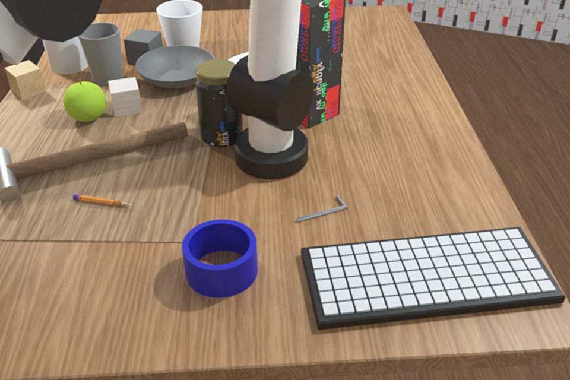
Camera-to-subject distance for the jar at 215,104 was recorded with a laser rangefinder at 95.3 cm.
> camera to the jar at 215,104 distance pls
95.3 cm.
